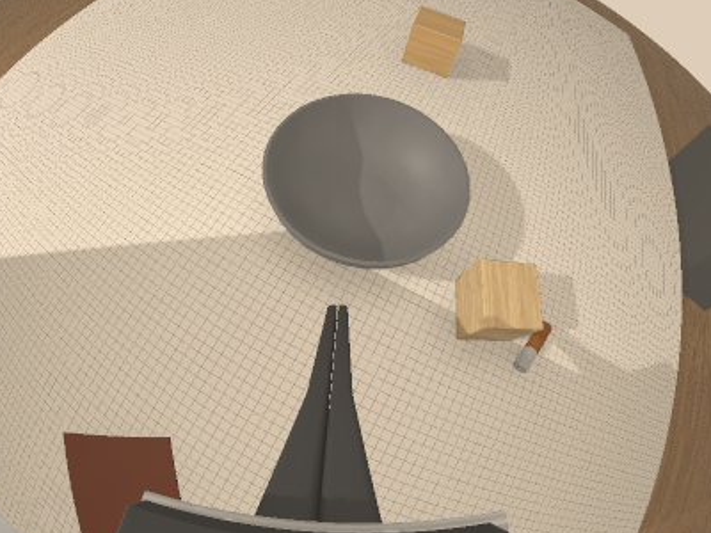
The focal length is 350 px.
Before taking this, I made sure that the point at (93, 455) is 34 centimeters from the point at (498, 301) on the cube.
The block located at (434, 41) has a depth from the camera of 35.4 centimeters.
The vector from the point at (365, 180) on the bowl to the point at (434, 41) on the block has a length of 21.2 centimeters.
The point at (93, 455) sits 19.8 centimeters from the camera.
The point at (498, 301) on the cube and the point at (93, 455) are 34 centimeters apart.
